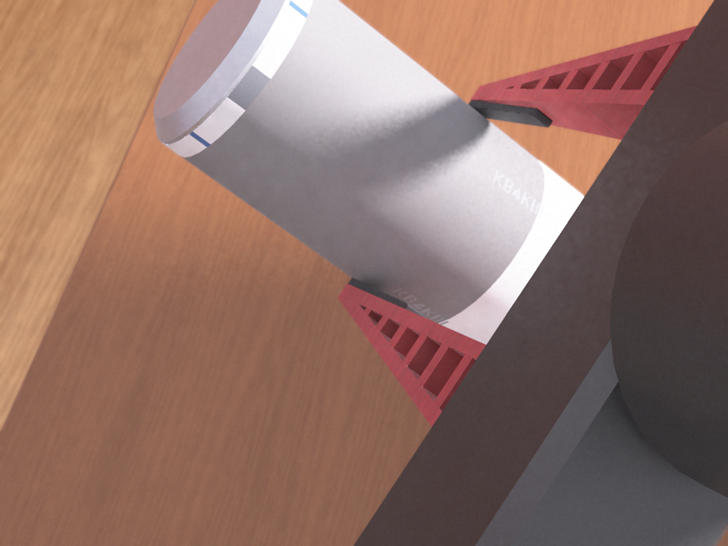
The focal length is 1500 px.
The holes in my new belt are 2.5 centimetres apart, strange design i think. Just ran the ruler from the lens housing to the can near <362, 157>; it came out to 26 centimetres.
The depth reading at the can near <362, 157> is 26 centimetres.
